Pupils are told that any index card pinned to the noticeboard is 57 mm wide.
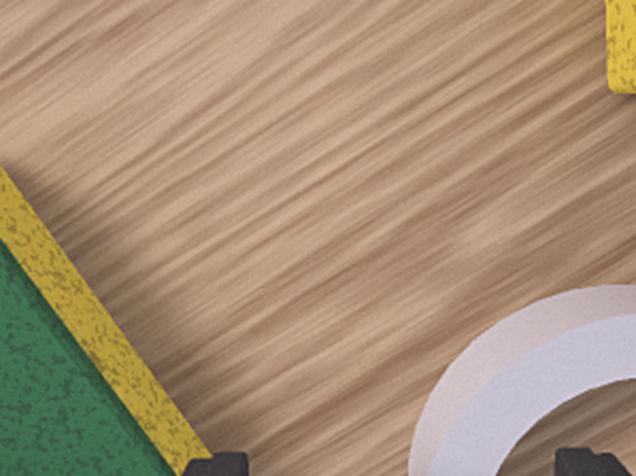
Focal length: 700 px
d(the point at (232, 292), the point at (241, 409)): 32 mm
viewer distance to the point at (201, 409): 182 mm
